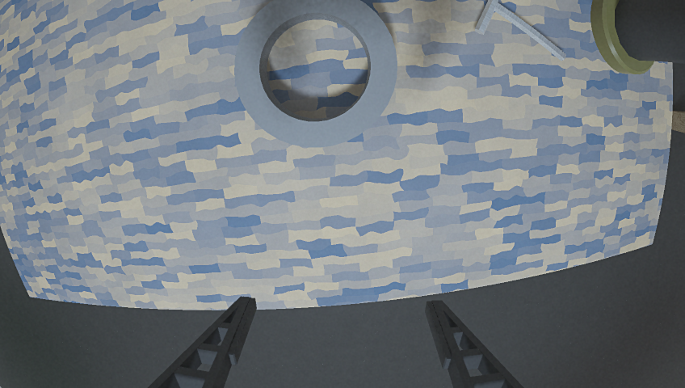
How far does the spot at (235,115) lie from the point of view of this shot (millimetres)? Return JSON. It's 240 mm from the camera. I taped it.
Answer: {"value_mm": 240}
